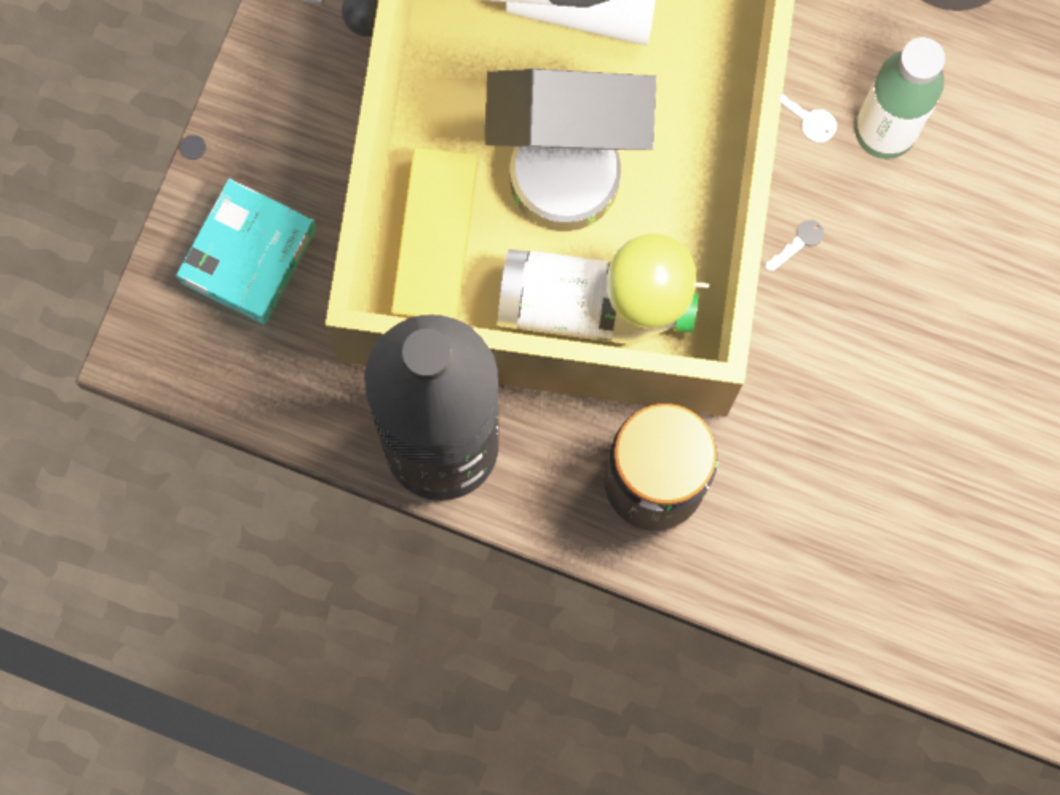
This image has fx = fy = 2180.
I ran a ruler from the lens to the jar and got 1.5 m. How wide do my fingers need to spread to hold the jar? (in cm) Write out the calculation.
Depth = 150.0 cm (your figure)
Endpoints: (611, 451), (709, 483)
Apparent size = √((709 - 611)² + (483 - 451)²) = 103 px
Physical size = depth · apparent size / focal length = 150.0 · 103 / 2180 = 7.1 cm
